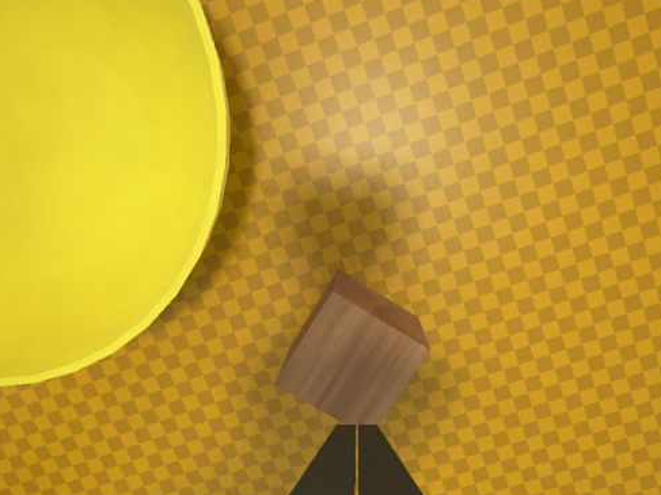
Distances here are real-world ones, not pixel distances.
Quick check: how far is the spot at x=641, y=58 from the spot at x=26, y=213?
That's roughly 0.301 m.
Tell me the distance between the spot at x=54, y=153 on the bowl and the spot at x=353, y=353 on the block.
The distance is about 0.174 m.
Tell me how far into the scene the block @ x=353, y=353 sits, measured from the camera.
Approximately 0.205 m.
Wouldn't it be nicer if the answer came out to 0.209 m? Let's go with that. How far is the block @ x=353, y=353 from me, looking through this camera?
Its depth is about 0.205 m.
